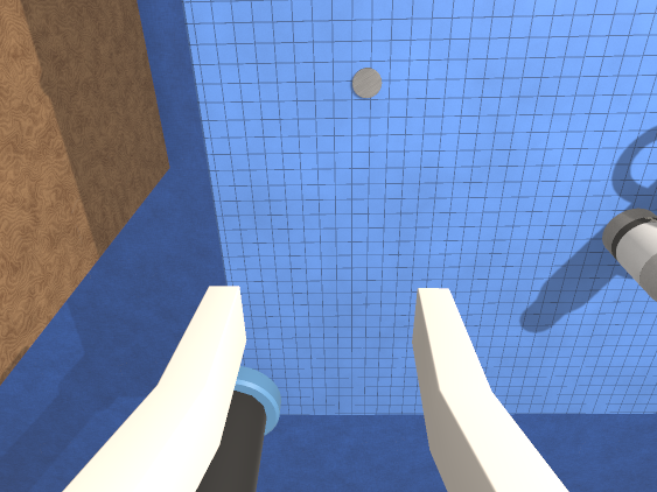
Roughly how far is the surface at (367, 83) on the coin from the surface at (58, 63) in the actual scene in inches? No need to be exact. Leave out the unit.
22
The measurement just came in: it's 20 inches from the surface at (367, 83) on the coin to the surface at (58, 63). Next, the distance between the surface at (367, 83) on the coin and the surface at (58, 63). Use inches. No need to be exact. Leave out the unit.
20
